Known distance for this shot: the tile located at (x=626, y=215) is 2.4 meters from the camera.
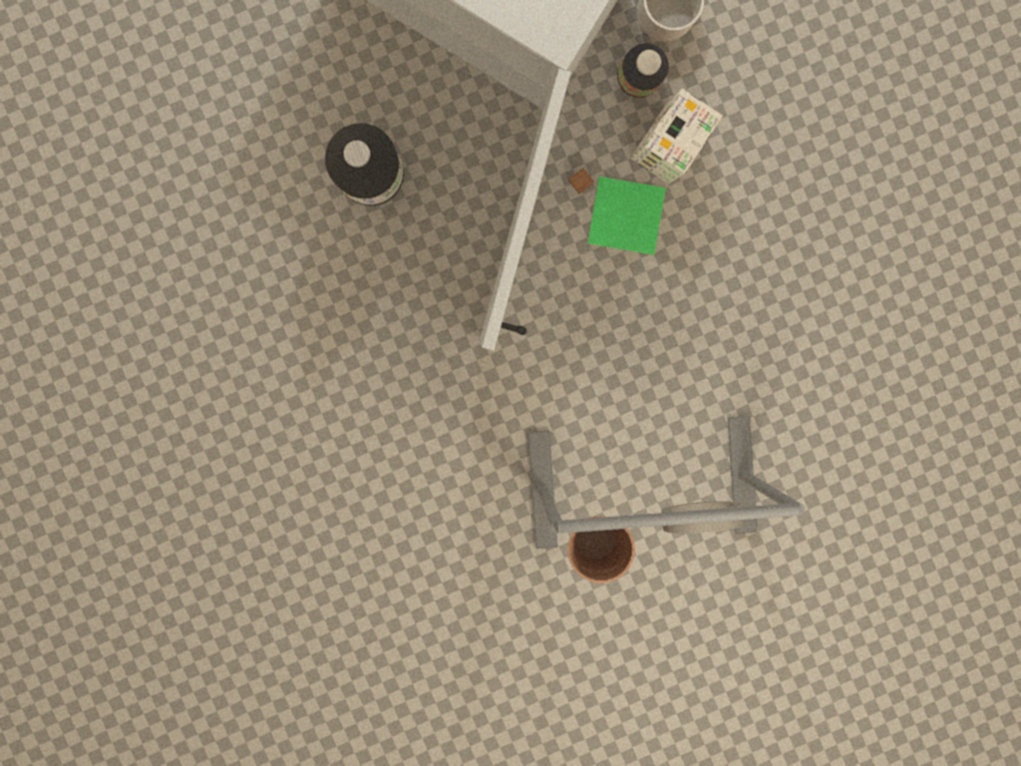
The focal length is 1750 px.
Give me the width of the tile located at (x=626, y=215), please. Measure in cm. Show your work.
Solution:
Distance from the camera = 240.0 cm (from the question)
Edges: (593, 209), (659, 221)
Size in pixels = sqrt((659 - 593)**2 + (221 - 209)**2) = 67 px
Physical size = distance from the camera * size in pixels / focal length = 240.0 * 67 / 1750 = 9.2 cm
